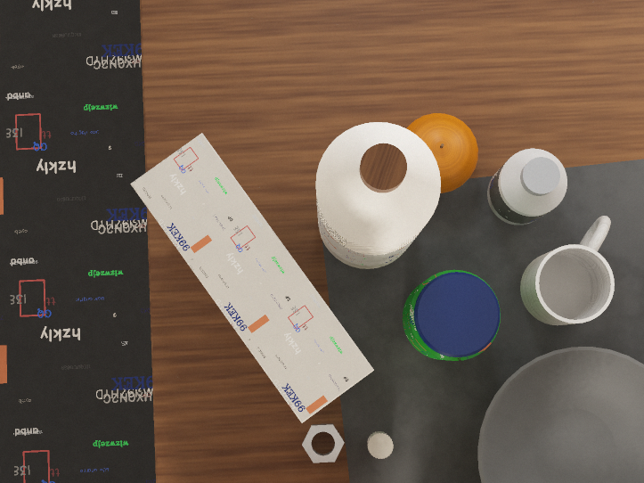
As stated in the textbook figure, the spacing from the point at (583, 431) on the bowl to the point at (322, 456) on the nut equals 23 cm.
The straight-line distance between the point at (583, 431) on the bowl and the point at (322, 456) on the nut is 23 cm.
